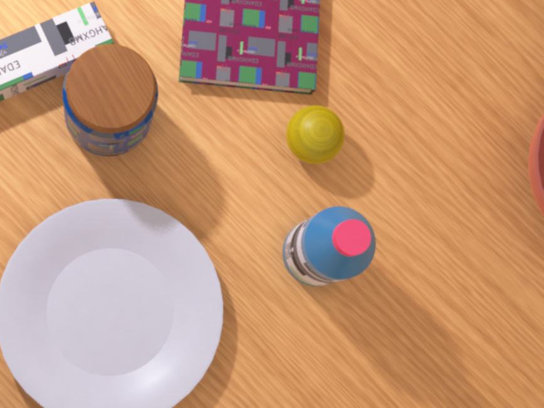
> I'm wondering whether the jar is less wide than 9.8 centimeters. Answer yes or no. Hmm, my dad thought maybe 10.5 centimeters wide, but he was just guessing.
Yes
